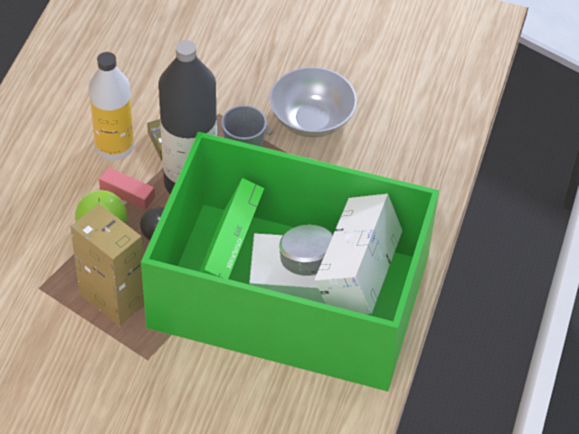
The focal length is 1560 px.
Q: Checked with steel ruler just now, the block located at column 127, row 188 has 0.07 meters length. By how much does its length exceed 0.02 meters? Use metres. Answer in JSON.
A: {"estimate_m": 0.05}
